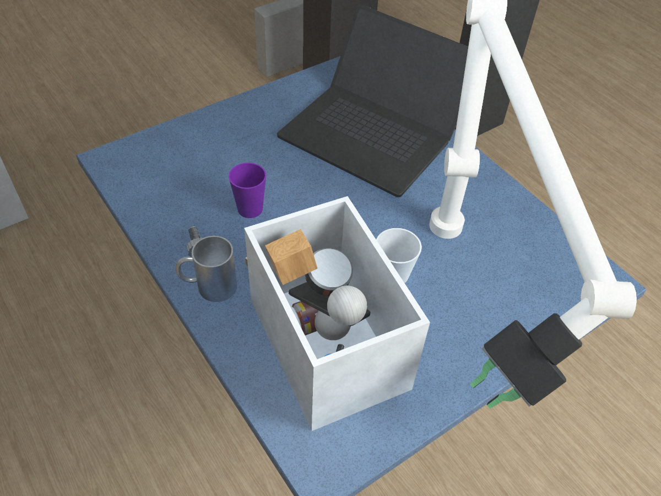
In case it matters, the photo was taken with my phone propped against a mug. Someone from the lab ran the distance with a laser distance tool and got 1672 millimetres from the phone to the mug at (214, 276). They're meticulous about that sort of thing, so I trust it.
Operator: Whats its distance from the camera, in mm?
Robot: 1672 millimetres.
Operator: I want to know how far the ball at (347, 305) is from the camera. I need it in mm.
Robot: 1448 millimetres.
